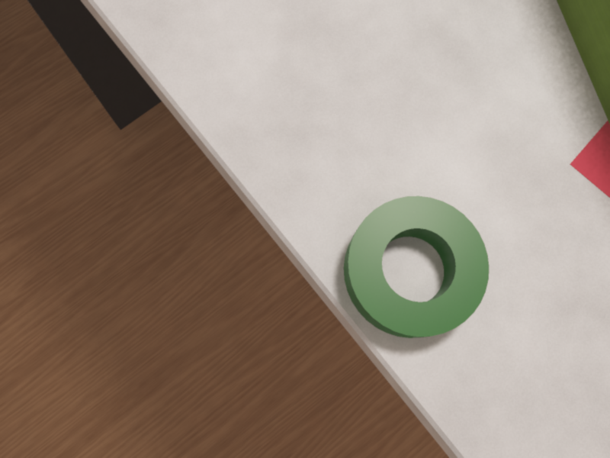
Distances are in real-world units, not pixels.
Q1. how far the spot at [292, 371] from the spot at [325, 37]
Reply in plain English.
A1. It comes to 817 mm.

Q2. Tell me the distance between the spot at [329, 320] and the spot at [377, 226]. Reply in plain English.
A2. Somewhere around 817 mm.

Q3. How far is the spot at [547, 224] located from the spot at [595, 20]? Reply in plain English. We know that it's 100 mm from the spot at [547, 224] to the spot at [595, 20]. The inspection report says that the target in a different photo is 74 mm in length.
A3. 100 mm, going by the figure you gave.

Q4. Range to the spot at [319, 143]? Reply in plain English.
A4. 285 mm from the camera.

